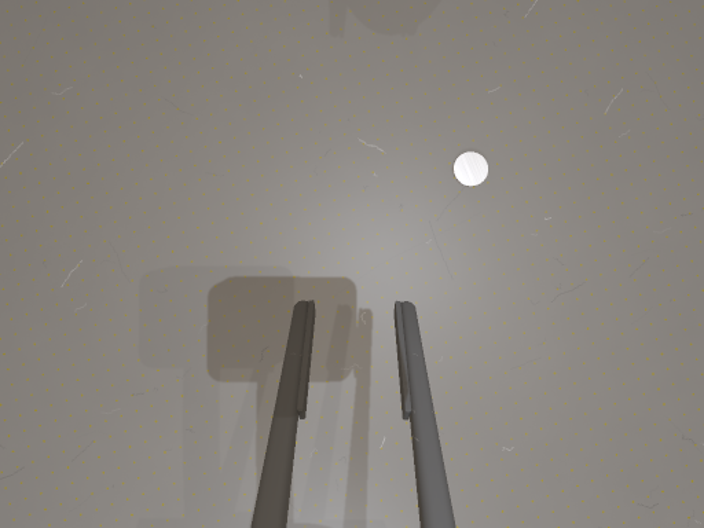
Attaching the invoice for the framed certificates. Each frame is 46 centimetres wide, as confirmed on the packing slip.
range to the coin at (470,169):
23 centimetres
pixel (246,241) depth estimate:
23 centimetres
